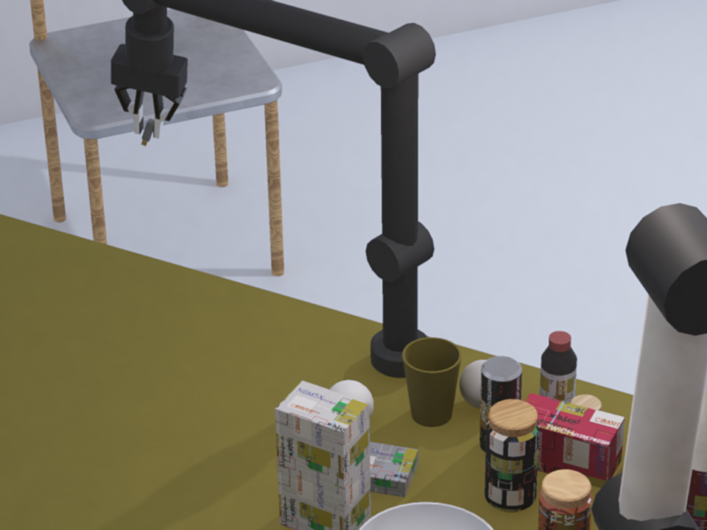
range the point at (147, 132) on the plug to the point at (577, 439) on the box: 0.86 m
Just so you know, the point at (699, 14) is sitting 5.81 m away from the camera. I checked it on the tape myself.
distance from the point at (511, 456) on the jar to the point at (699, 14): 3.15 m
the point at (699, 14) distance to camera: 5.81 m
